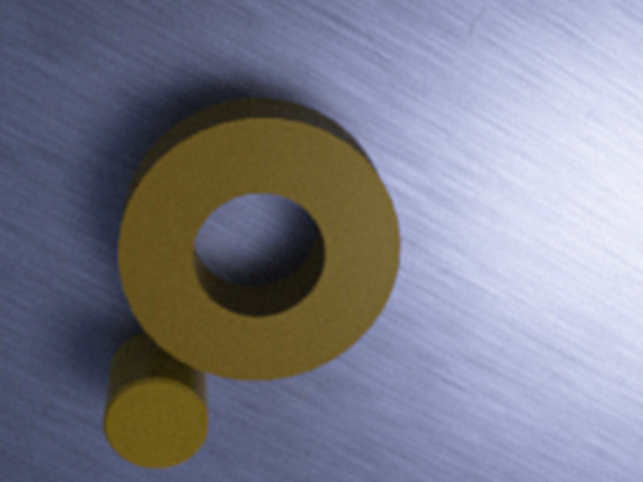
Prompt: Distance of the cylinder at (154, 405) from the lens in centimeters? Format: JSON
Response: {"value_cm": 26.2}

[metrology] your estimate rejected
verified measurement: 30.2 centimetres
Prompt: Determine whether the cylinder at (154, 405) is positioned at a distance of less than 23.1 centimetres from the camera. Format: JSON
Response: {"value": false}

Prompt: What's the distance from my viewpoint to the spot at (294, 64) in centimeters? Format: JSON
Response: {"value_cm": 30.6}

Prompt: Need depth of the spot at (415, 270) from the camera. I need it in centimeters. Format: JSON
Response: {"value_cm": 33.2}

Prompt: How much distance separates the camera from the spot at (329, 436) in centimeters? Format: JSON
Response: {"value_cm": 35}

